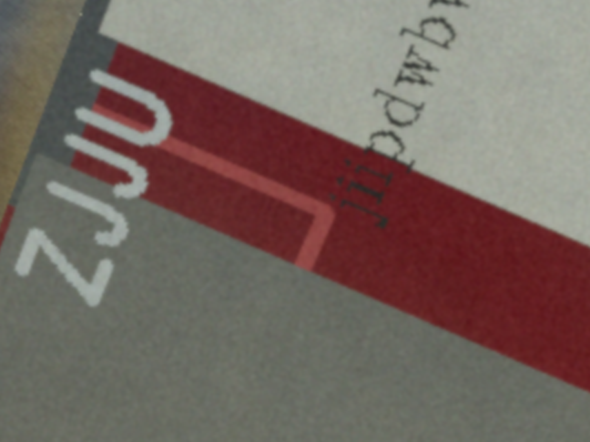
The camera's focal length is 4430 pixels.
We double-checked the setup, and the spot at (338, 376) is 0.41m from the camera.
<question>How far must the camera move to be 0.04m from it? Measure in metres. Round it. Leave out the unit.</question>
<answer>0.37</answer>
